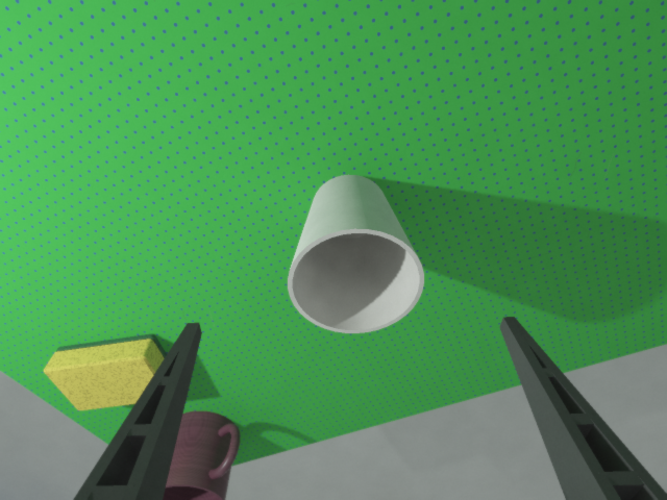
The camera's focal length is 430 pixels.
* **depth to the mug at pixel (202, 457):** 0.471 metres.
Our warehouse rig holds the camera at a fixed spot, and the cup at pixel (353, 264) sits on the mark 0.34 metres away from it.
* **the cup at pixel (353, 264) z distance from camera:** 0.34 metres.
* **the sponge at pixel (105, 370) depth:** 0.415 metres.
